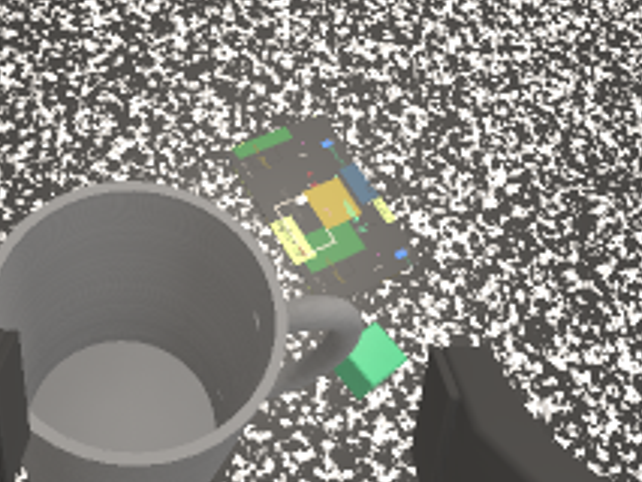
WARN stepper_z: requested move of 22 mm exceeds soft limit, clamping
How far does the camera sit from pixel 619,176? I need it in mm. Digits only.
412

